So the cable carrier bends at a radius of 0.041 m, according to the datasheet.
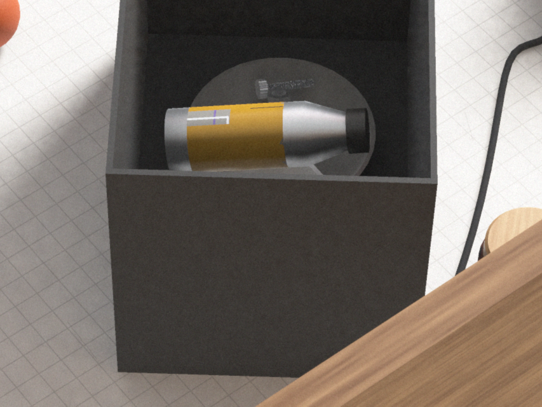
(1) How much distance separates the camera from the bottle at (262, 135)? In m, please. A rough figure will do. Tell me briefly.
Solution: 1.7 m.
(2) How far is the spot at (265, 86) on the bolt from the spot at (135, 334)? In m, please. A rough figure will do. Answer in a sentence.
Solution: The distance is about 0.2 m.
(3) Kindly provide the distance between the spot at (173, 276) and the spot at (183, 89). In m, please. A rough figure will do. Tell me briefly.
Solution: About 0.3 m.
